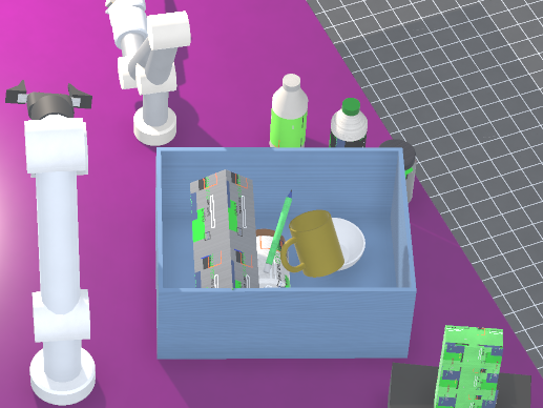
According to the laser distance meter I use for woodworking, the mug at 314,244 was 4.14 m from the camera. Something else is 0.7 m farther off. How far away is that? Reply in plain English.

That would be 4.84 m.

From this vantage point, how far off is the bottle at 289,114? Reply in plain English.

The depth is 4.34 m.

